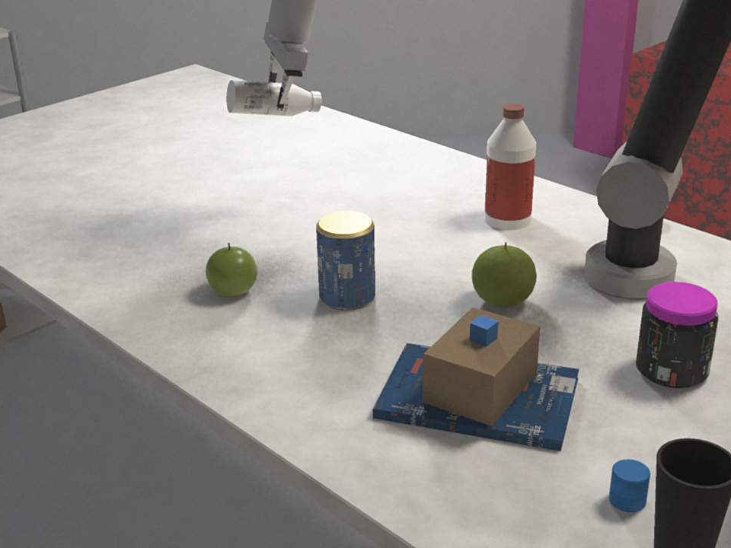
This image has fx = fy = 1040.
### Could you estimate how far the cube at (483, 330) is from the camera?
Around 1.107 m.

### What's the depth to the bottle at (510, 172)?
About 1.489 m.

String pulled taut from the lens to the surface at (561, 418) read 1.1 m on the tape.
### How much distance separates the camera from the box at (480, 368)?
Depth: 1.073 m.

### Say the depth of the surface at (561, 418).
That's 1.1 m.

